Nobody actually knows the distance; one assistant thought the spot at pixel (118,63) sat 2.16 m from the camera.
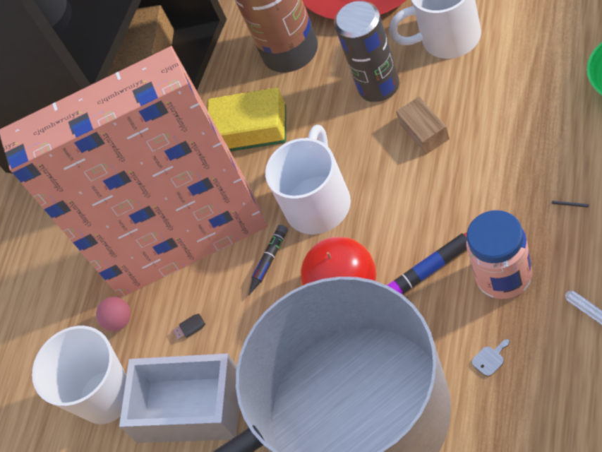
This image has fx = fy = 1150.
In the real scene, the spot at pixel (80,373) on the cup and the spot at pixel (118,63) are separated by 0.41 m, point to point.
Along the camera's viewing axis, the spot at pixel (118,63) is 1.47 m out.
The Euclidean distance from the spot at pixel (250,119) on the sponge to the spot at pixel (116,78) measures 0.28 m.
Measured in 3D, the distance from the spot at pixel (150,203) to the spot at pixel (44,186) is 0.13 m.
